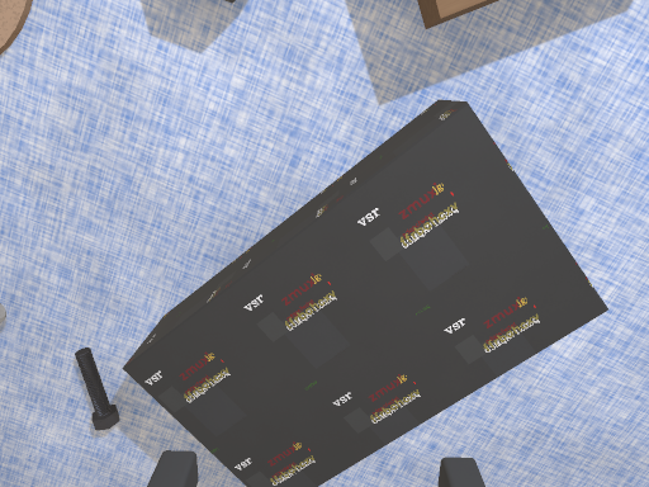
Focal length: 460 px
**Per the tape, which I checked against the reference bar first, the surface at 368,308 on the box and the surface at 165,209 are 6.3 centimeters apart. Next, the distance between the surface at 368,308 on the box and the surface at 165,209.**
6.3 centimeters.

